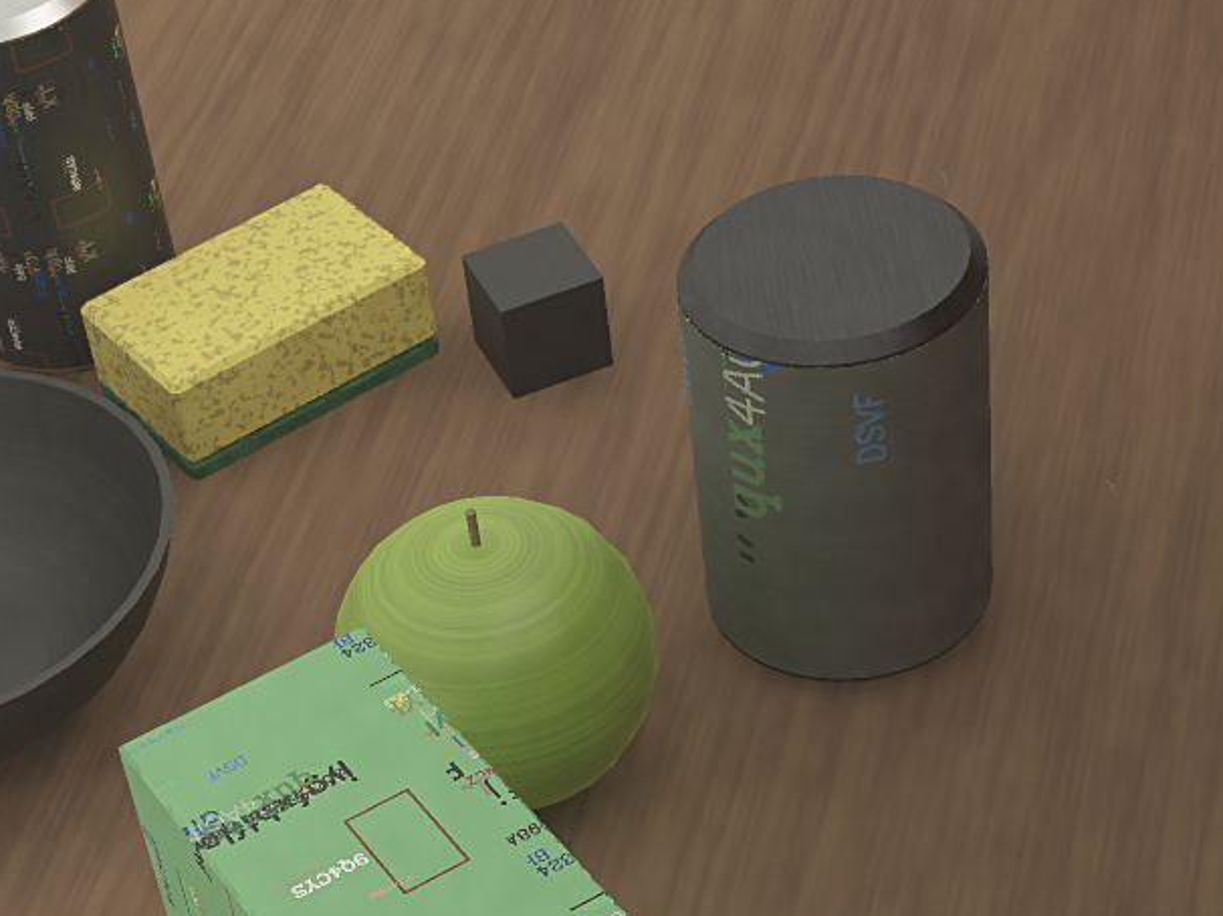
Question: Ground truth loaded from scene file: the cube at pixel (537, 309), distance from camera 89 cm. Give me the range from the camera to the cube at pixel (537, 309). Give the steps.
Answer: Distance = 89.0 cm (from the question)
Answer: 89.0 cm
